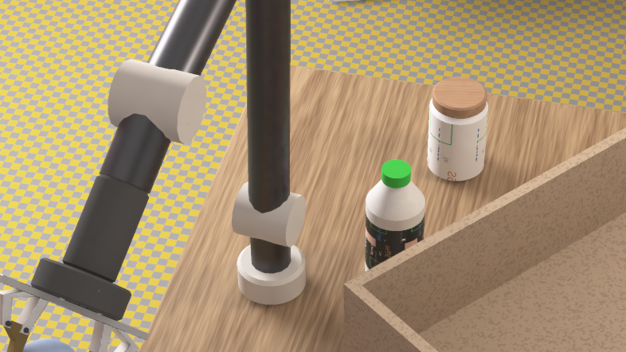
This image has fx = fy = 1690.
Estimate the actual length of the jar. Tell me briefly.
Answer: It's about 0.12 metres long.
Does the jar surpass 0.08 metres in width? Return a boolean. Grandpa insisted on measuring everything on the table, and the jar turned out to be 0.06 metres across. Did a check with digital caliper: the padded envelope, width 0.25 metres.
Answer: False.
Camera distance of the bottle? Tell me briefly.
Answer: It's 1.62 metres away.
